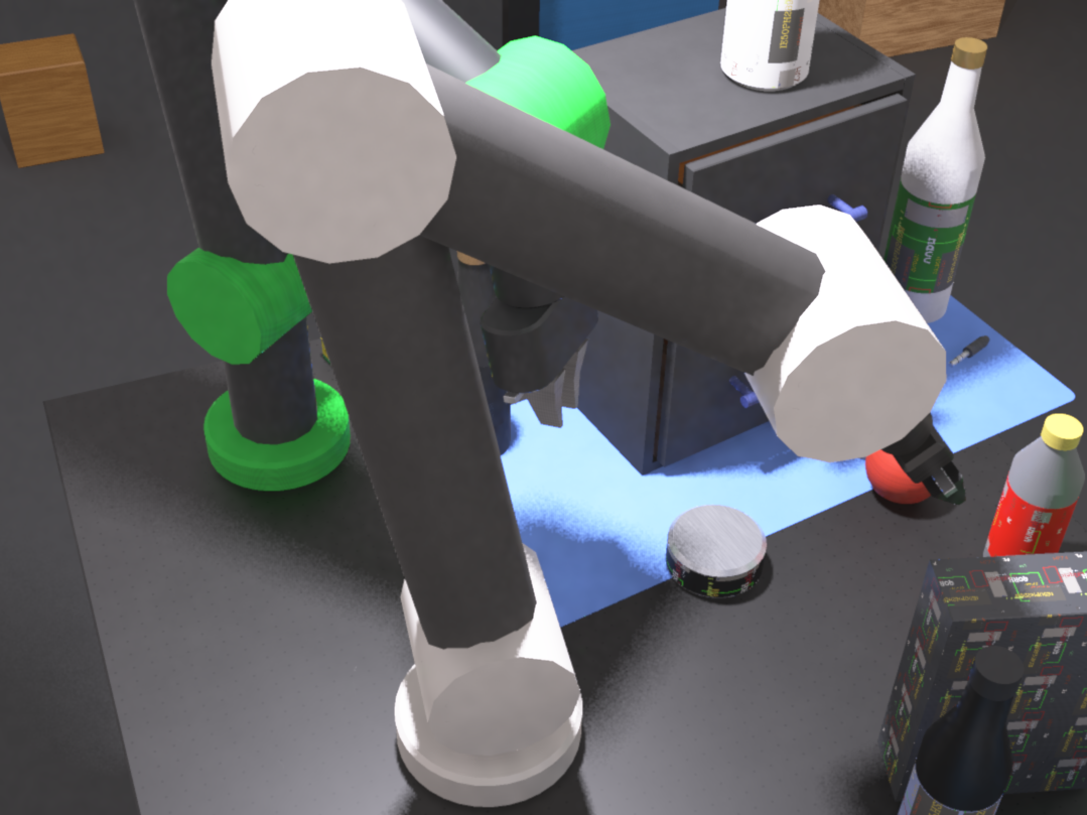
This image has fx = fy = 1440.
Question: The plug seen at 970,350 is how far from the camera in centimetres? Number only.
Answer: 147.8

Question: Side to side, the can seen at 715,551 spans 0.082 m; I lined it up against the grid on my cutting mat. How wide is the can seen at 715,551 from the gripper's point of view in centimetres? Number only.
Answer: 8.2

